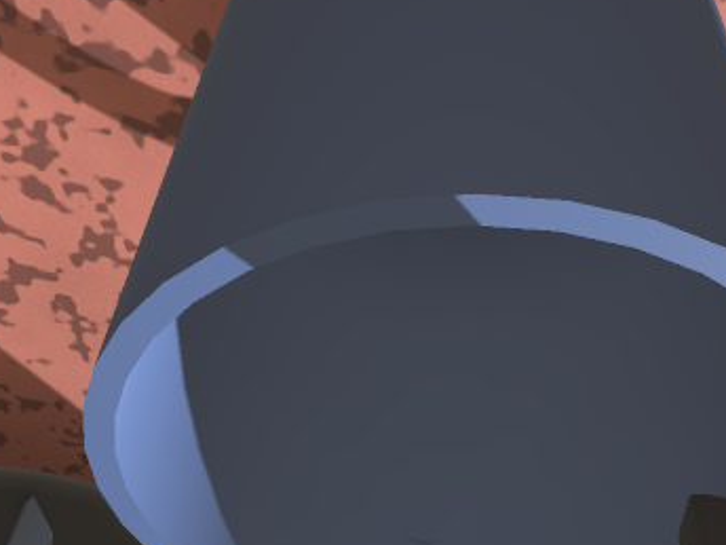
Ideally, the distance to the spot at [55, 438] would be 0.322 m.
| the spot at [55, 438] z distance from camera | 0.26 m. |
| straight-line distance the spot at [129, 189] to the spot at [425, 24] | 0.122 m. |
